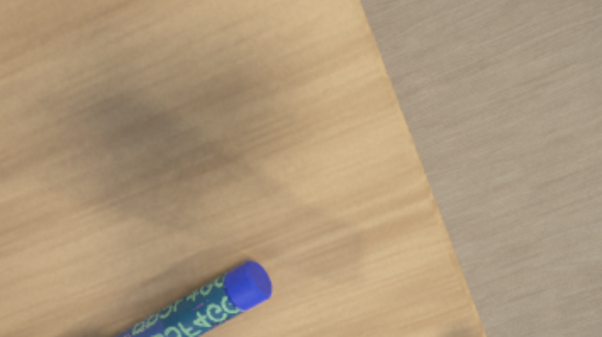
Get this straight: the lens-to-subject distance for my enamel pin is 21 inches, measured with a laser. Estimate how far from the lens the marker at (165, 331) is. 7 inches
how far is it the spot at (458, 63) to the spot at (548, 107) 8 inches
